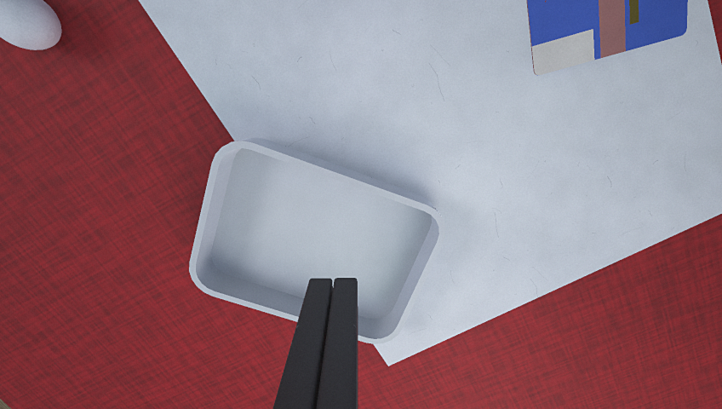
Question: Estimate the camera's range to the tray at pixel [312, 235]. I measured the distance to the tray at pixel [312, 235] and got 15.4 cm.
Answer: 15.4 cm

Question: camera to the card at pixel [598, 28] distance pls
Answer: 12.9 cm

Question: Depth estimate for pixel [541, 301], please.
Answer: 17 cm

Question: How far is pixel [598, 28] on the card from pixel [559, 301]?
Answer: 13.4 cm

